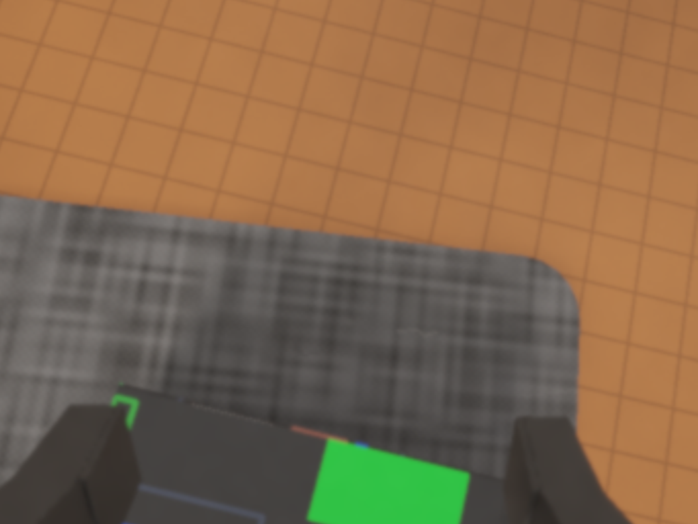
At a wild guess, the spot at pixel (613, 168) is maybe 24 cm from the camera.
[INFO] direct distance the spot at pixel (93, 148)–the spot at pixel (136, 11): 4.6 cm.
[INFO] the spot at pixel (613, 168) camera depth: 20.4 cm.
